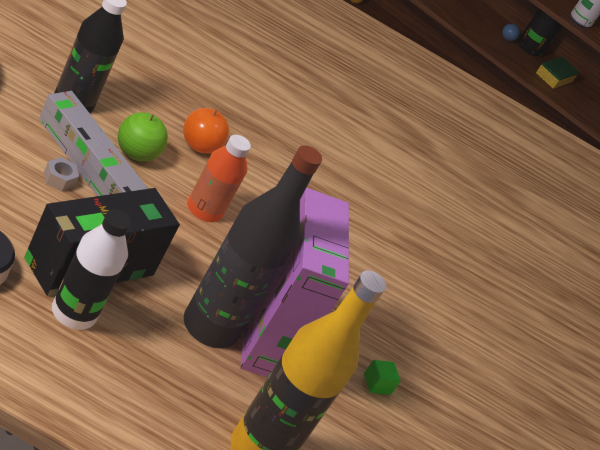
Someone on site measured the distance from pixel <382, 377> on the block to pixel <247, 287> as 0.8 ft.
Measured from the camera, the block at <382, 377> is 5.8 ft away.
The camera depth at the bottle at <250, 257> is 5.3 ft.
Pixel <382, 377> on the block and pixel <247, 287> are 0.8 ft apart.
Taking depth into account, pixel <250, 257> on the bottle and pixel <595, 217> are 3 ft apart.
